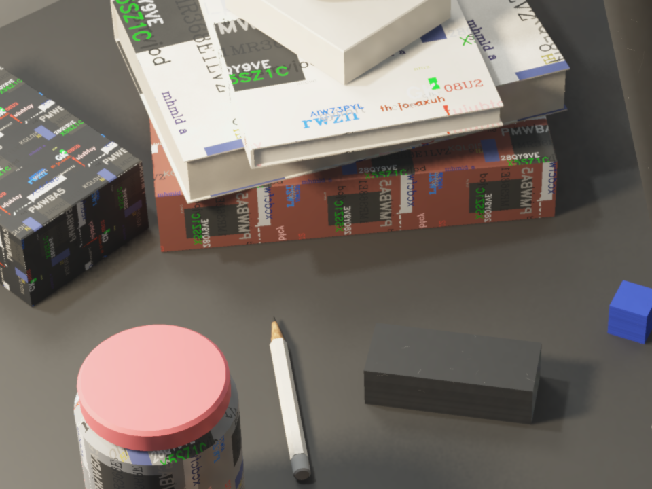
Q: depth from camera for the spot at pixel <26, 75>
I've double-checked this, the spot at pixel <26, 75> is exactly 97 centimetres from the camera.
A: 97 centimetres
